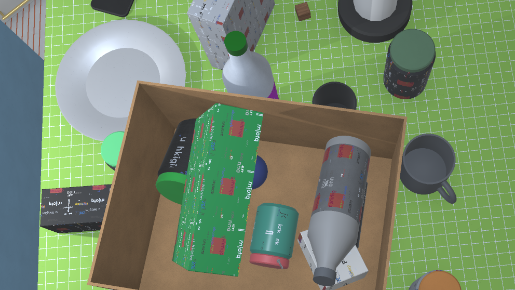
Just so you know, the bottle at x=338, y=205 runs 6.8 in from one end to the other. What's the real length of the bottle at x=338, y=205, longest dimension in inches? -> 6.8 in.
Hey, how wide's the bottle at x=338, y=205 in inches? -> ~2 in.
